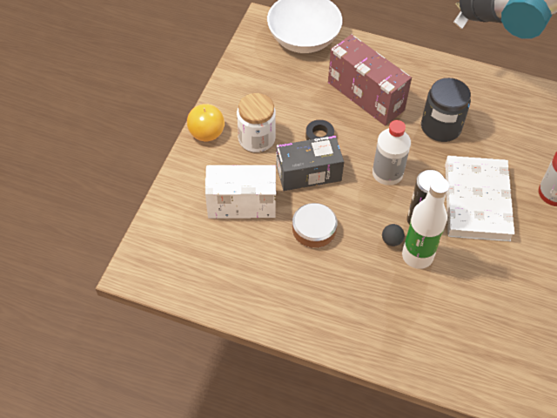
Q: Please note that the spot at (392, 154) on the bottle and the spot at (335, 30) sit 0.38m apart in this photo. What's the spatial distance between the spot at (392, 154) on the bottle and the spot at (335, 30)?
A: 0.38m
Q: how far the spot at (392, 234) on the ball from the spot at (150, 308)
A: 0.43m
